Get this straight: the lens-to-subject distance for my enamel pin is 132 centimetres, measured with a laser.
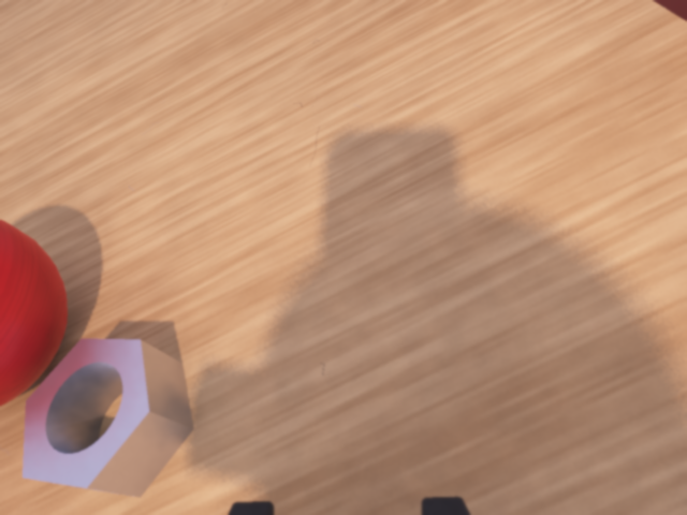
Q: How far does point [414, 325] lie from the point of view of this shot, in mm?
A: Looks like 137 millimeters.
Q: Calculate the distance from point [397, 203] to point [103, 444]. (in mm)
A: Just about 108 millimeters.
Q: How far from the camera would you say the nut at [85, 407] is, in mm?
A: It's about 149 millimeters away.
